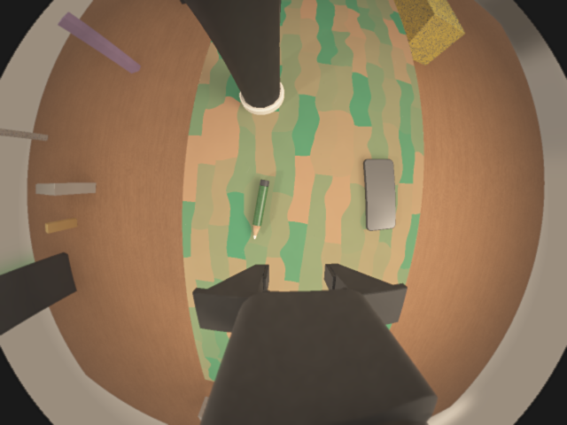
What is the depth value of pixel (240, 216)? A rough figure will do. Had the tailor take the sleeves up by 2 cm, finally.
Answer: approx. 38 cm
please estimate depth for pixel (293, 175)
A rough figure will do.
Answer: approx. 37 cm
